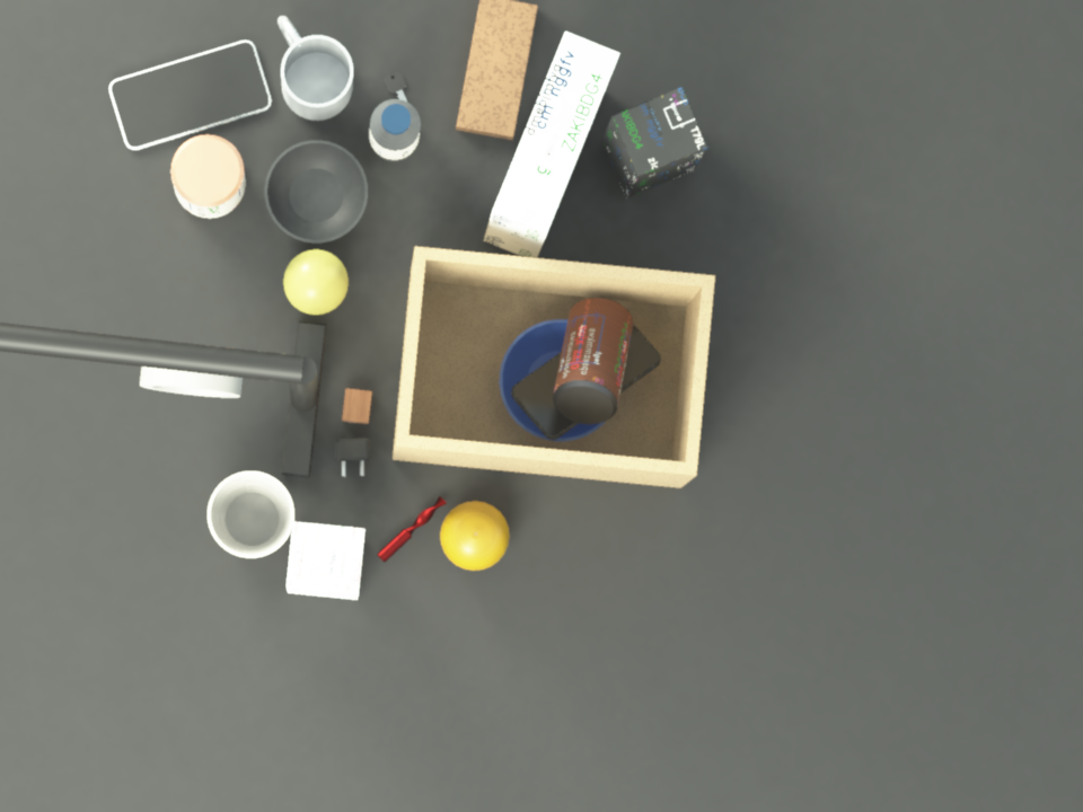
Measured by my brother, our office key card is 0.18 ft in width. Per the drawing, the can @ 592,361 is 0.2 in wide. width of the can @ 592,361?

That 0.2 in doesn't fit this picture. I'd estimate 0.2 ft.

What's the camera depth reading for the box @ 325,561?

16.5 ft.

